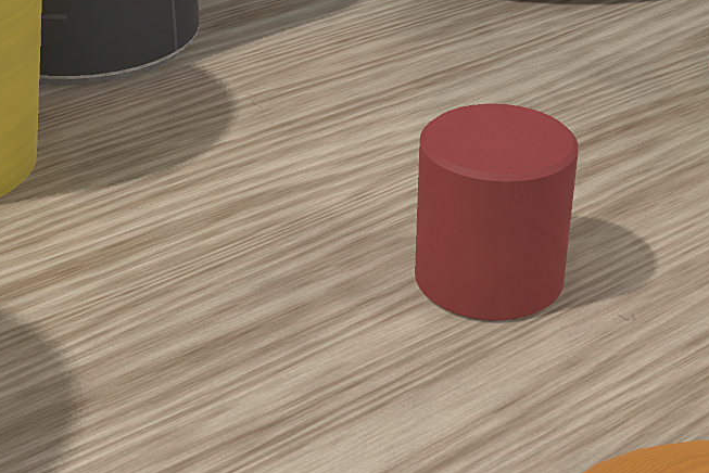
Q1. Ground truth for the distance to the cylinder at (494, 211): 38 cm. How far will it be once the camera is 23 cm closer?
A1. That comes to 15 cm.

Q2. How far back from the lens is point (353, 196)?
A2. Depth: 46.4 cm.

